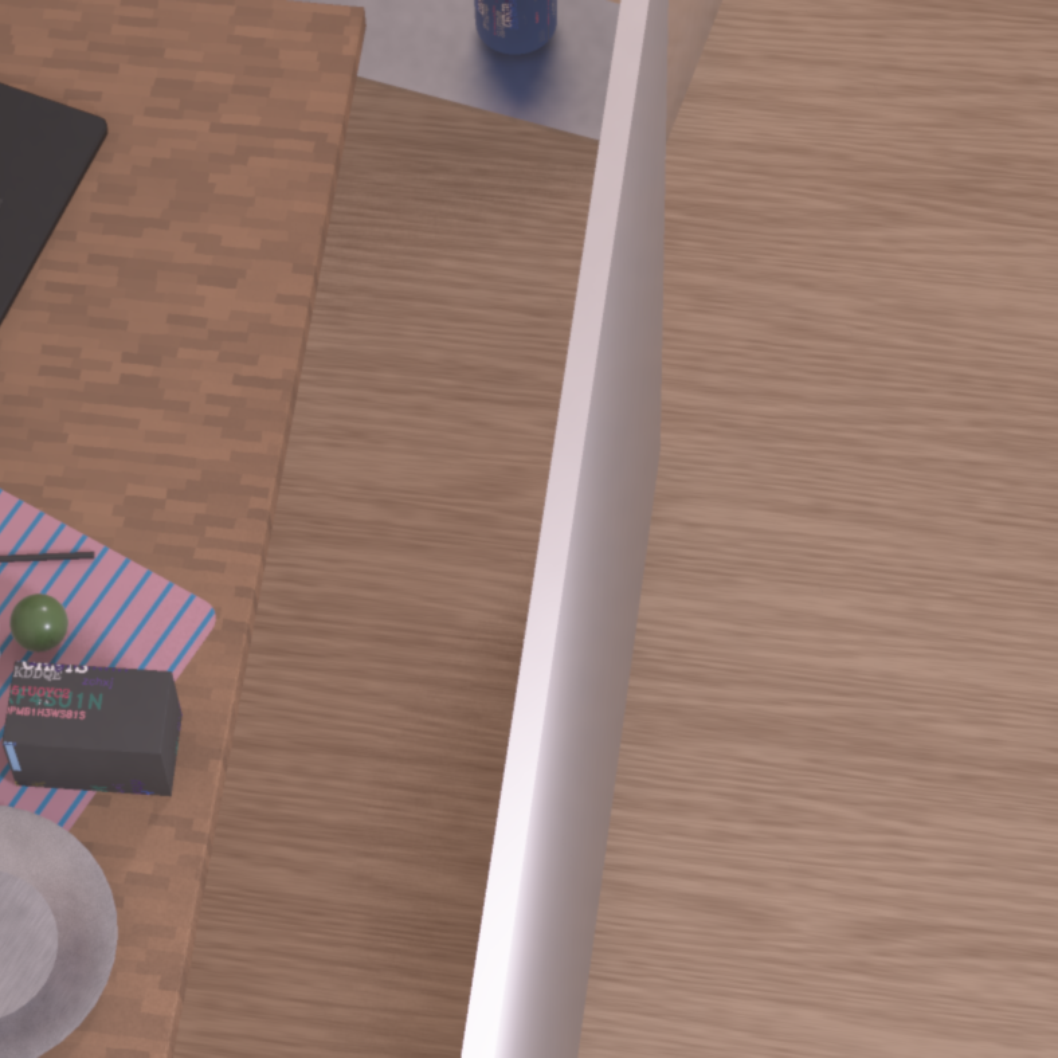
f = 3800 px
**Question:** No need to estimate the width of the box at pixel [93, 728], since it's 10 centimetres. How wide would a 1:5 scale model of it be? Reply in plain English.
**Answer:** Going by the figure you gave, it's 2 centimetres.

